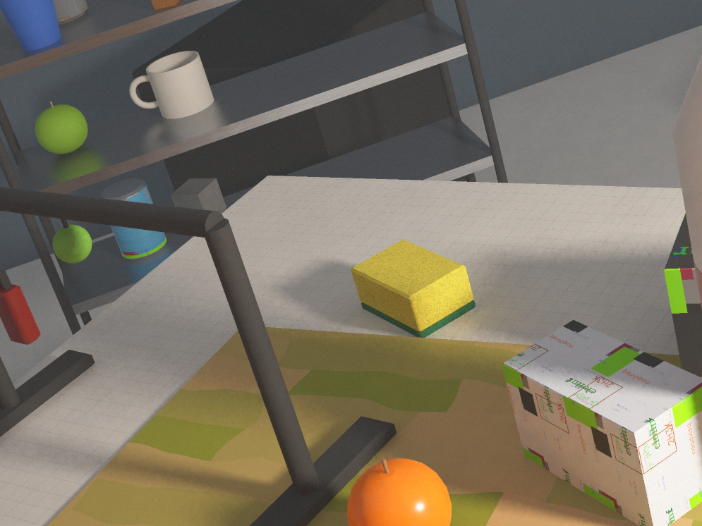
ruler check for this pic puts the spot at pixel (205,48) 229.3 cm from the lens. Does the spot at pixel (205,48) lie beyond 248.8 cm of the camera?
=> no
